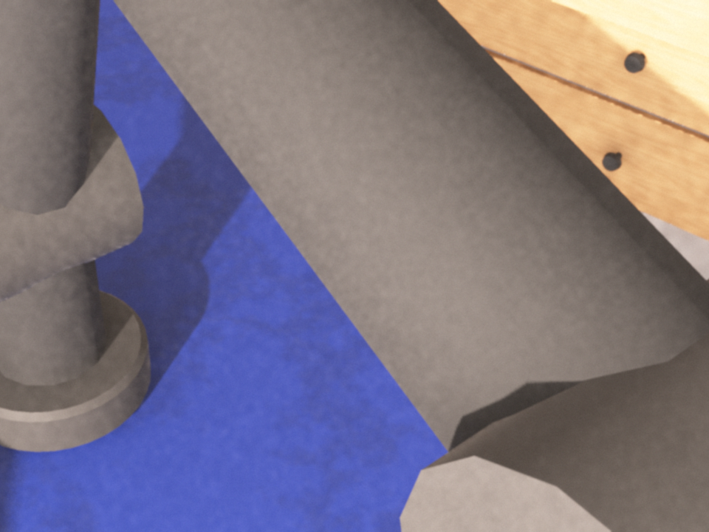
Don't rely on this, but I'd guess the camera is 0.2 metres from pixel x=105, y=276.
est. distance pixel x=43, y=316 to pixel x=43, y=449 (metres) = 0.09
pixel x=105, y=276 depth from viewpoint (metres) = 0.822
